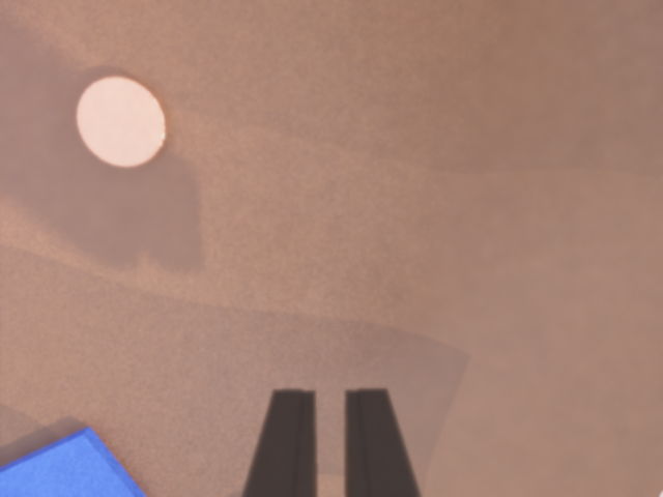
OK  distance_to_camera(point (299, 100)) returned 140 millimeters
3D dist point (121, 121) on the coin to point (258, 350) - 81 millimeters
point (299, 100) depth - 140 millimeters
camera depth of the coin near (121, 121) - 140 millimeters
